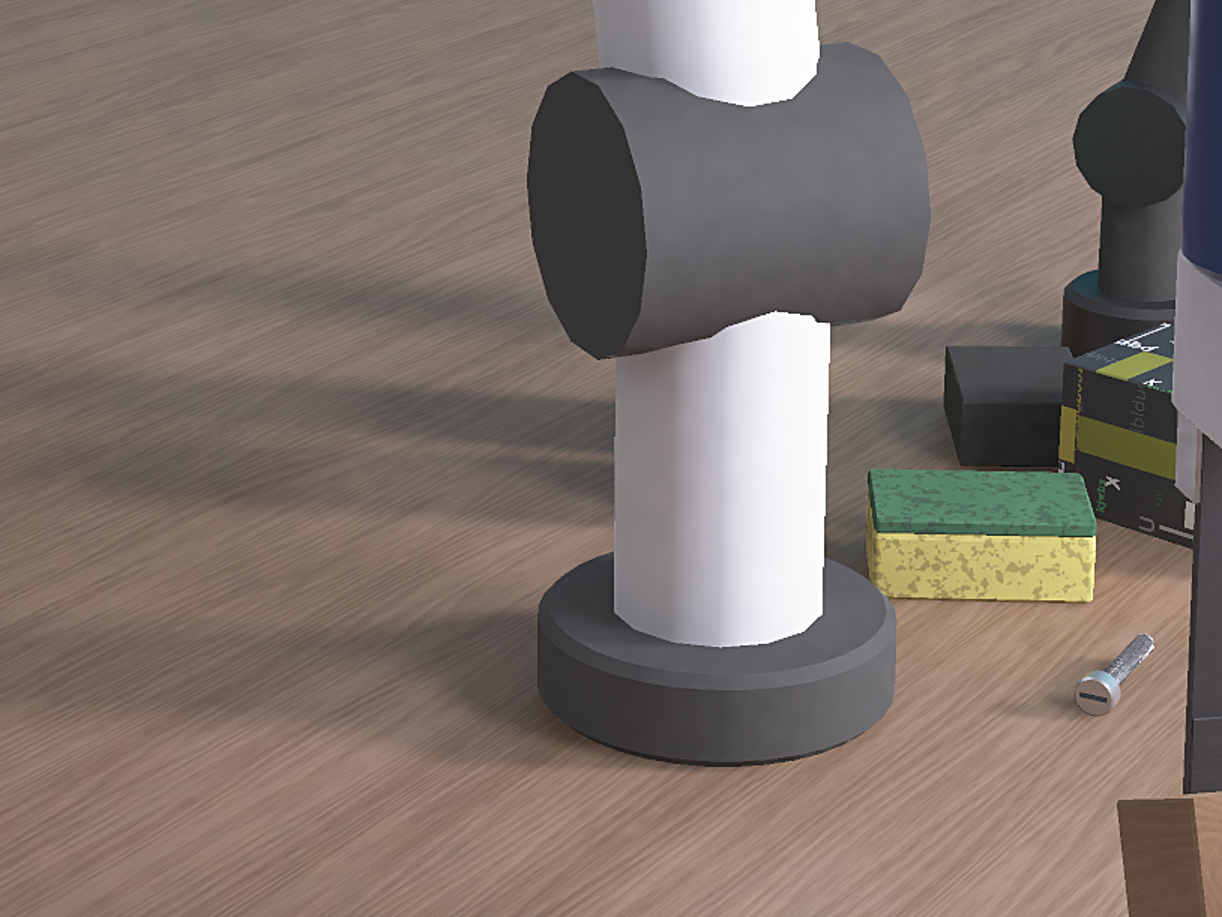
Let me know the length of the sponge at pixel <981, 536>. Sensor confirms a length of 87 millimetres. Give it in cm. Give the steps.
Actual span = 8.7 cm (given)
Answer: 8.7 cm
